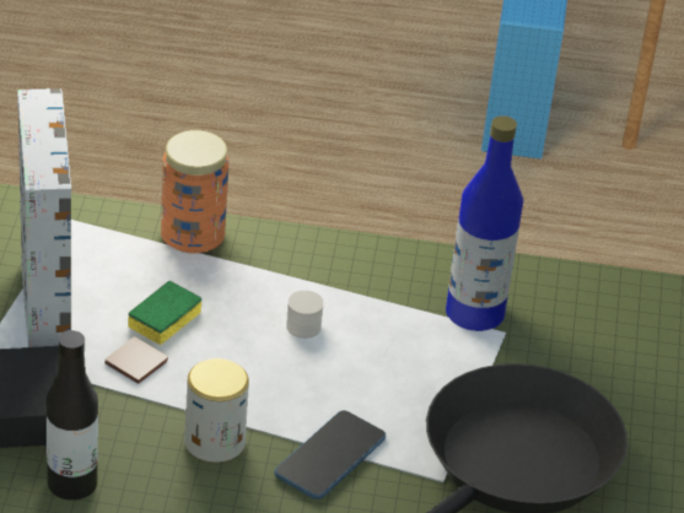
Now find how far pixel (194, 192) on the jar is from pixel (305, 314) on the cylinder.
0.22 m
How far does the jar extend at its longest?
0.16 m
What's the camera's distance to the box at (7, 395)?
2.88 m
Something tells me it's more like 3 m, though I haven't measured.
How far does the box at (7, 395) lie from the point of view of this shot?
2.88 m
